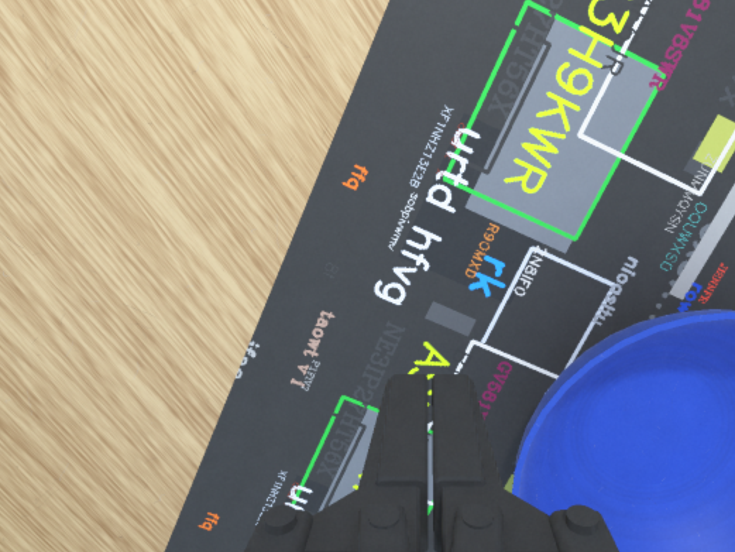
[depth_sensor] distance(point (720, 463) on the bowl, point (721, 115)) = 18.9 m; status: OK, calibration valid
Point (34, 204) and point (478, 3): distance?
23.4 cm
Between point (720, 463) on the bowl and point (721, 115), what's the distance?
About 18.9 cm, going by the photo. Is 18.9 m a typo?
